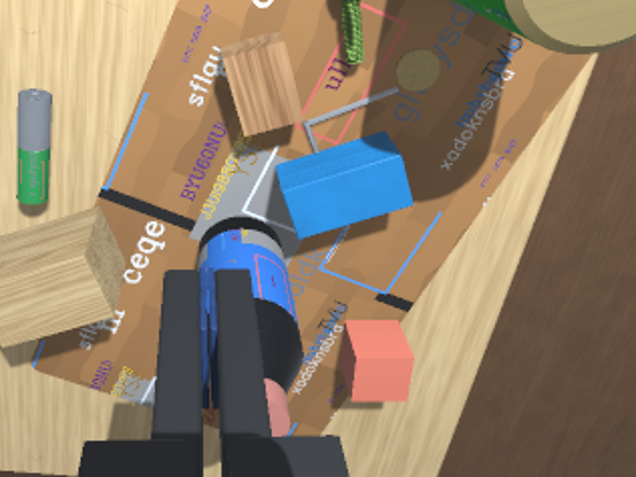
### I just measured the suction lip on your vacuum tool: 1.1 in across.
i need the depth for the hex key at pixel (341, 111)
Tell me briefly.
Close to 13.9 in.

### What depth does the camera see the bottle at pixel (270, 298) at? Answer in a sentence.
I'd estimate 12.6 in.

